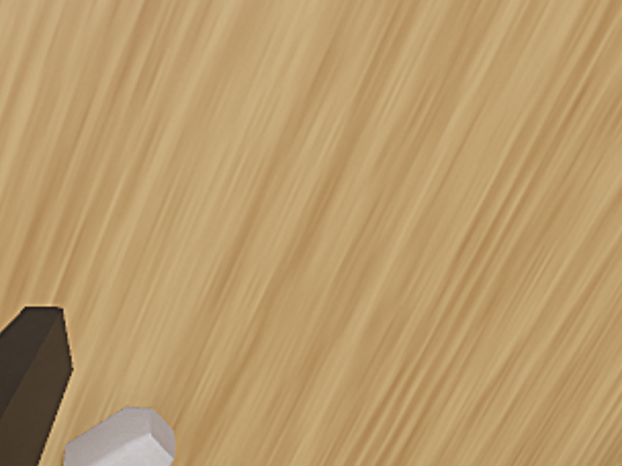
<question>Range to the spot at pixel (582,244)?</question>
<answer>About 27.1 cm.</answer>
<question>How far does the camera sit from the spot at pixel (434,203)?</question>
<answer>About 25.8 cm.</answer>
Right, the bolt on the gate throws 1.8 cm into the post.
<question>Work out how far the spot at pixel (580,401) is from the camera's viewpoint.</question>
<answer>About 29.8 cm.</answer>
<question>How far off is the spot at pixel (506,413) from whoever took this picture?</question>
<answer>About 29.6 cm.</answer>
